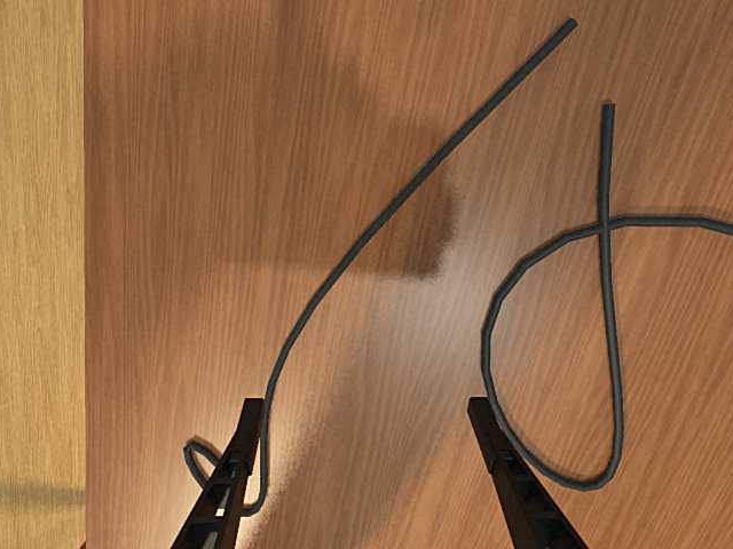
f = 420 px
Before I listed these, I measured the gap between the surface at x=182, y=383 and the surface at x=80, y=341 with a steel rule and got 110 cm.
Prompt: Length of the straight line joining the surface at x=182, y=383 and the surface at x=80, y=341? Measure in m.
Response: 1.1 m

